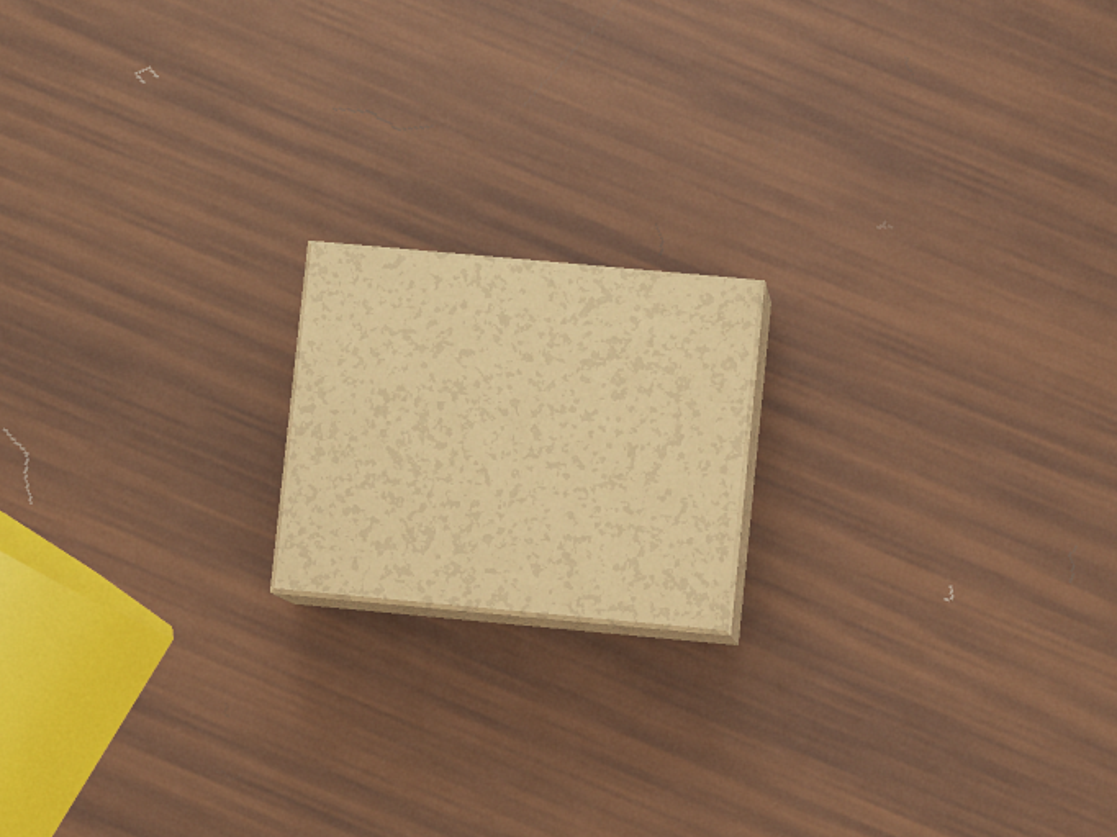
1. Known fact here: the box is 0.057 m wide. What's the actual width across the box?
0.057 m
